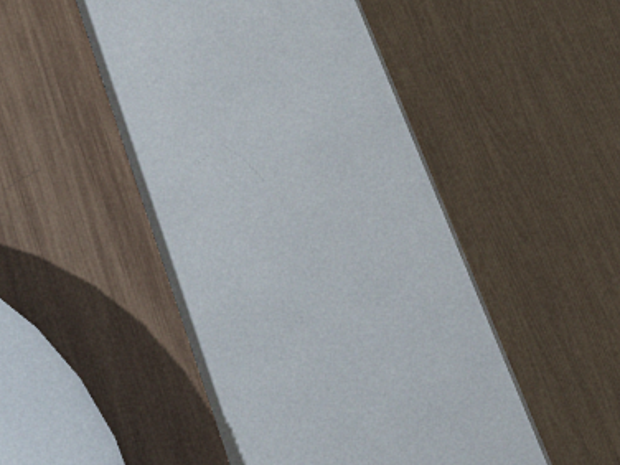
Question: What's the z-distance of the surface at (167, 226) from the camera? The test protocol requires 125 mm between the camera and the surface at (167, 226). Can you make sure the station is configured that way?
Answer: 246 mm

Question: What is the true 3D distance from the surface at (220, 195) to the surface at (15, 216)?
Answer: 65 mm

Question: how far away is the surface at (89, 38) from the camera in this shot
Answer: 255 mm

